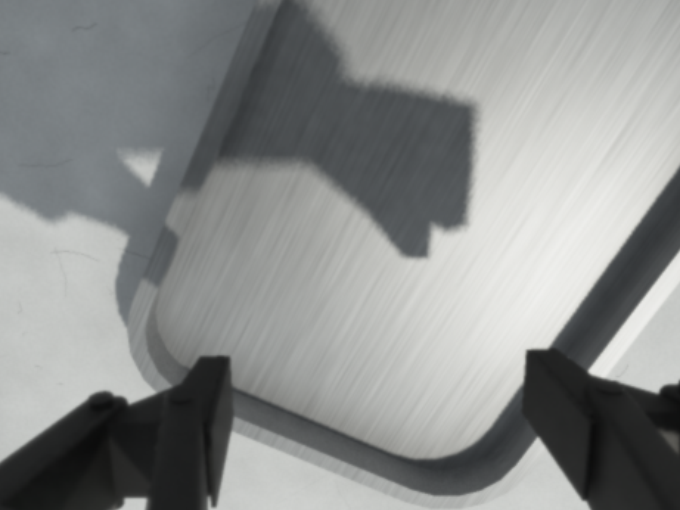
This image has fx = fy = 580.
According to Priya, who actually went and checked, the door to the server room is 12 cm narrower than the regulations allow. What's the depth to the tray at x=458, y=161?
16 cm.
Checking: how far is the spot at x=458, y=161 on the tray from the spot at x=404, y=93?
2.4 cm.
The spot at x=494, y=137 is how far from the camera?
15.8 cm.
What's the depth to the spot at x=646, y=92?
15.5 cm.
